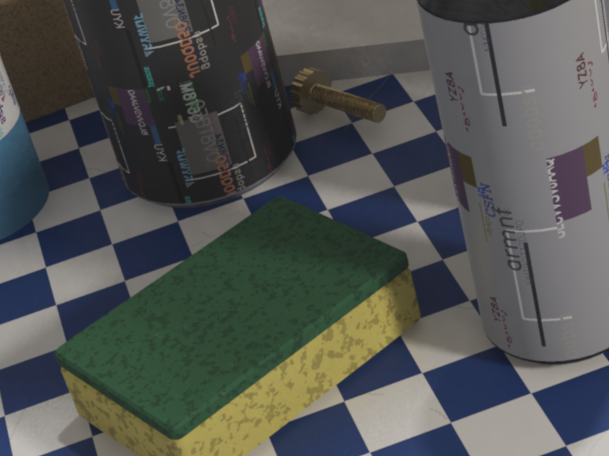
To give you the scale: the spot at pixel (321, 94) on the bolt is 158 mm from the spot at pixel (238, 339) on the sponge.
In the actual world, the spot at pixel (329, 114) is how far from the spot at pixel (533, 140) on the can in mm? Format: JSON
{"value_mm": 196}
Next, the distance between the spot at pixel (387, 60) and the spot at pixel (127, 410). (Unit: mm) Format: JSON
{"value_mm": 213}
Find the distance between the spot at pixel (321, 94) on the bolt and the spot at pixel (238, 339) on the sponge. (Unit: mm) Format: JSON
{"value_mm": 158}
